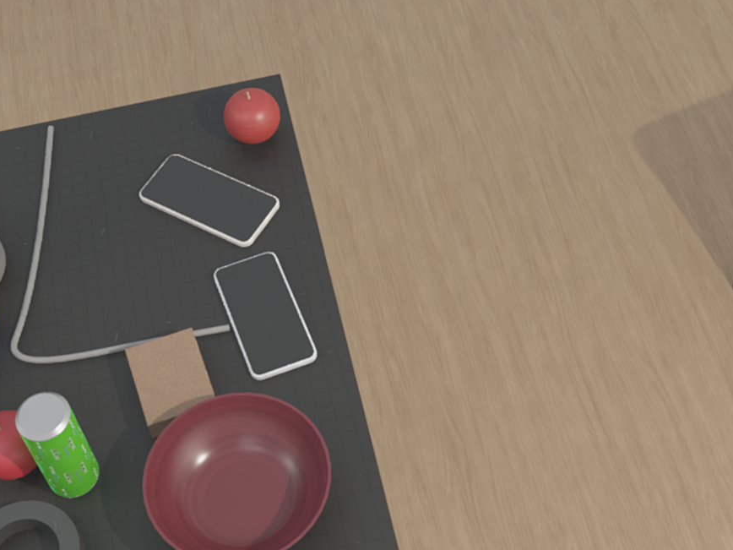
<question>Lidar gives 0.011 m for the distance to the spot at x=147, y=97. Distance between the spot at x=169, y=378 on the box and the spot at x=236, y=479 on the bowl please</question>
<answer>About 0.13 m.</answer>
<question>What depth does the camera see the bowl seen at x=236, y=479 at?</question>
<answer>About 1.33 m.</answer>
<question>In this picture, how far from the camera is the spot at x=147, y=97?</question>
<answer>That 0.011 m doesn't fit this picture. I'd estimate 2.84 m.</answer>
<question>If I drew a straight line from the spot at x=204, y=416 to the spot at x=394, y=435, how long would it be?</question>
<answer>About 1.04 m.</answer>
